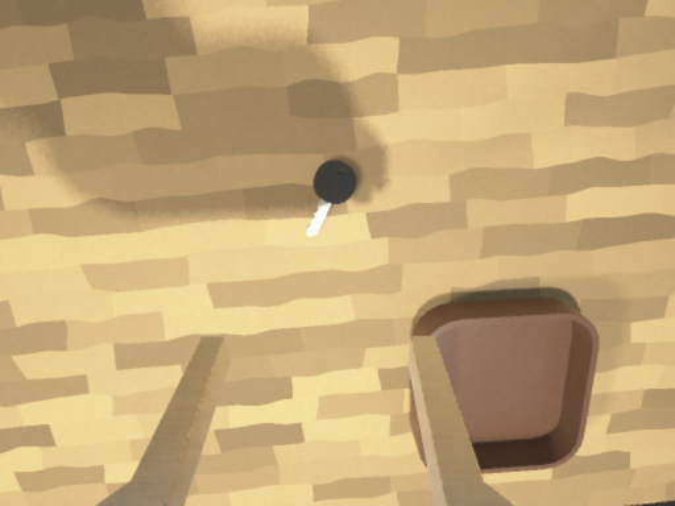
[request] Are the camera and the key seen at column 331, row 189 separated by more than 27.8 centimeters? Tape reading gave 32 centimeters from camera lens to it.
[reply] Yes.
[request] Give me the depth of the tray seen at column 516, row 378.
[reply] ~38.1 centimeters.
